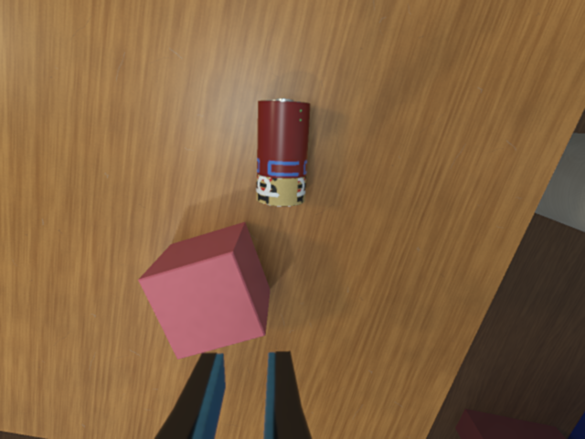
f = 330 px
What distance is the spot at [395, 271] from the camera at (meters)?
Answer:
About 0.207 m.
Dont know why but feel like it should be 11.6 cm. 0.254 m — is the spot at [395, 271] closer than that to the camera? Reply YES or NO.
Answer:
YES.
